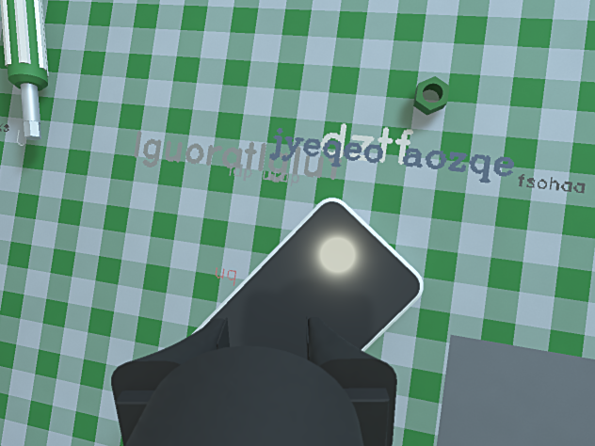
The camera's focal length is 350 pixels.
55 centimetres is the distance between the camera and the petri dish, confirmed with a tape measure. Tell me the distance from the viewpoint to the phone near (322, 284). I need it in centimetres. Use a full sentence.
The camera sees the phone near (322, 284) at a depth of 19.2 centimetres.
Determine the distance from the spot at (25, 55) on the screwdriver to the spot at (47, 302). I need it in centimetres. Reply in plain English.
Straight-line distance, the spot at (25, 55) on the screwdriver to the spot at (47, 302): 15.4 centimetres.
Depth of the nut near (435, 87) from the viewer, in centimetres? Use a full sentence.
The distance between the lens and the nut near (435, 87) is 19.1 centimetres.
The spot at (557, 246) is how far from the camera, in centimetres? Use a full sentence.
Seen from the camera, the spot at (557, 246) lies at a depth of 18.3 centimetres.
